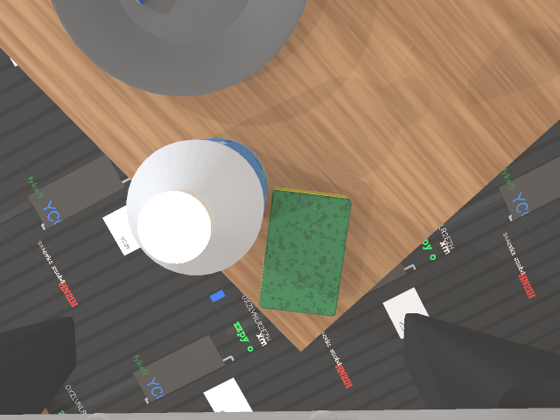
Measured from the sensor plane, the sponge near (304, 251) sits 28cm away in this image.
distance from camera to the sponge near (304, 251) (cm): 28
